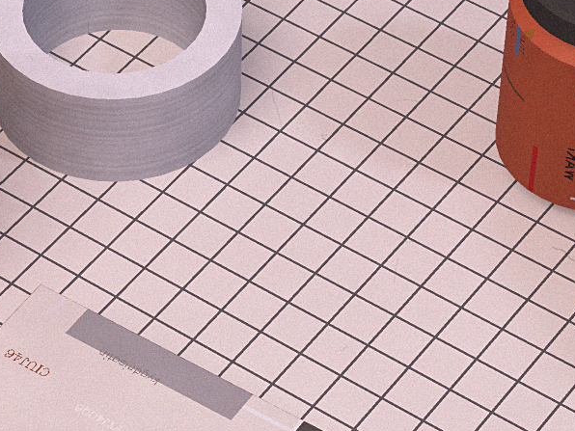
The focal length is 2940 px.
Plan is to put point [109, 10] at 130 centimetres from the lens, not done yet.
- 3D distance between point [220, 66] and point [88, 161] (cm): 6.7
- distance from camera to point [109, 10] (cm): 126.1
